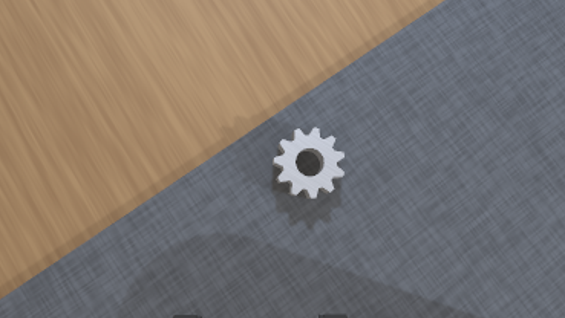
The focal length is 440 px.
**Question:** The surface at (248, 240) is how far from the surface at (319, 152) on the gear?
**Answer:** 4.8 centimeters

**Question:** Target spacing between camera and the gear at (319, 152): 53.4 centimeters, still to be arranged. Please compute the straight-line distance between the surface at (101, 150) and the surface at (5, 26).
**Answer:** 7.3 centimeters

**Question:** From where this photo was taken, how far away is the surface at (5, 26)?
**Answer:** 19.2 centimeters

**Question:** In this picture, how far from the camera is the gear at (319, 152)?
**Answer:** 18.7 centimeters

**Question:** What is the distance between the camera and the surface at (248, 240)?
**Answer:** 18.8 centimeters

